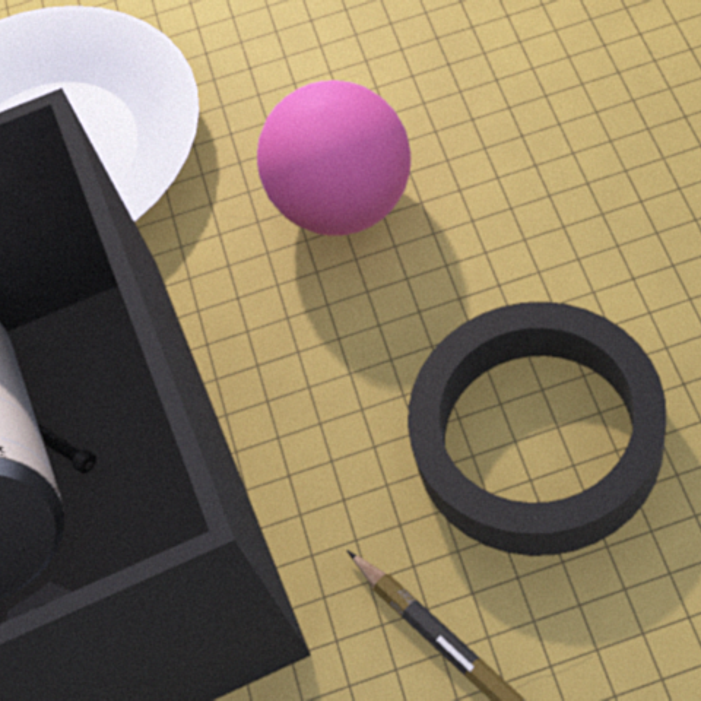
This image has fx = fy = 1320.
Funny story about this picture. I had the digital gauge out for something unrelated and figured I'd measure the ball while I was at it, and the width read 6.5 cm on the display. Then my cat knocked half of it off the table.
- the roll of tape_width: 10 cm.
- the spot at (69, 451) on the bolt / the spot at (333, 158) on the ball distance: 16.3 cm.
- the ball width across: 6.5 cm.
